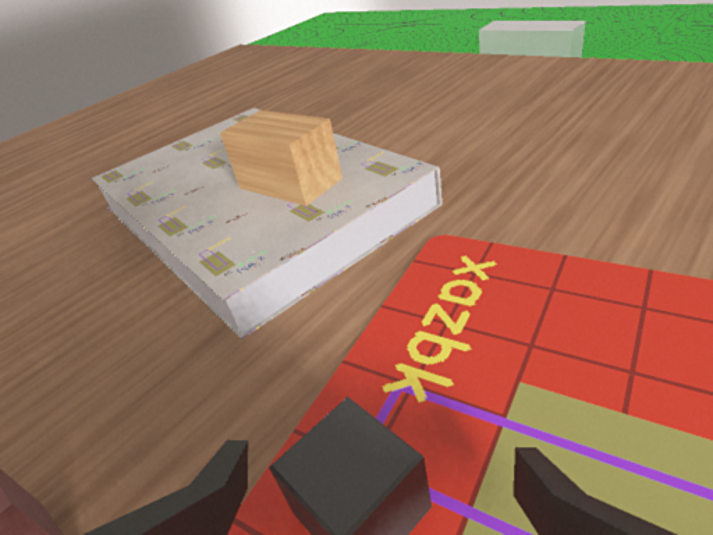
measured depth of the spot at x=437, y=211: 289 millimetres.
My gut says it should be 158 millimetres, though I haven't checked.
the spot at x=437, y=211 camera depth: 289 millimetres.
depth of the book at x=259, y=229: 258 millimetres.
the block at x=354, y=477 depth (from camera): 132 millimetres.
